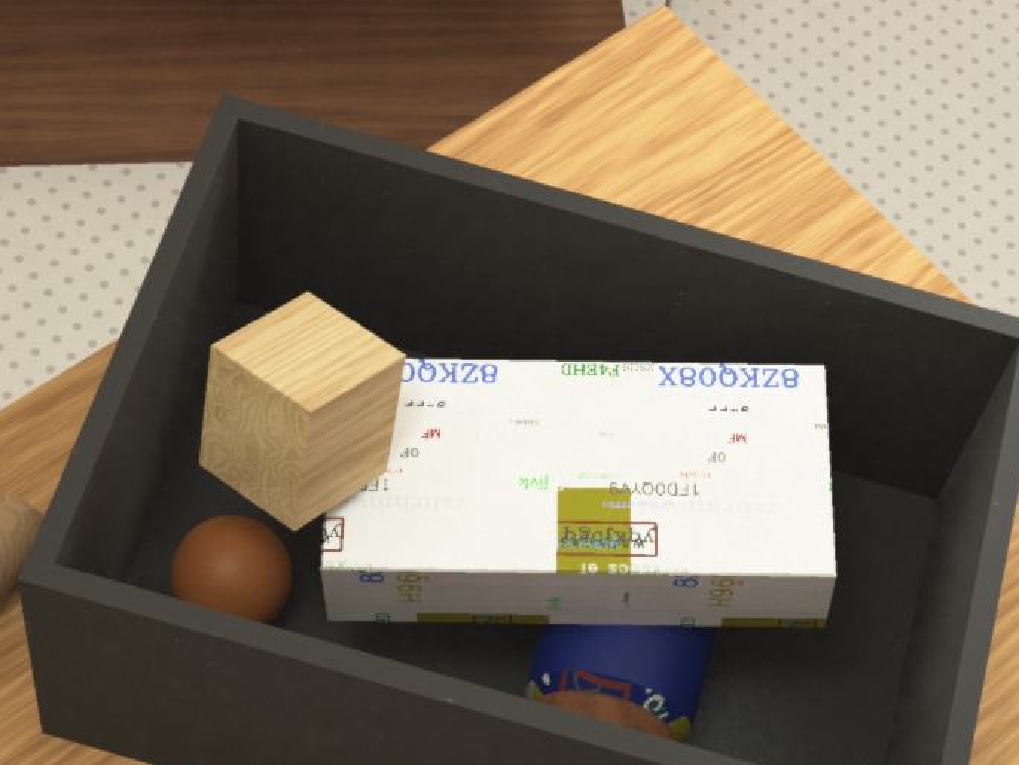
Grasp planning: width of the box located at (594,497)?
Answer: Approx. 9 centimetres.
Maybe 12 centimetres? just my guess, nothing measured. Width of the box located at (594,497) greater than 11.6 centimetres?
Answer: Nope.
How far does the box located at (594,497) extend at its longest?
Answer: Approx. 15.8 centimetres.
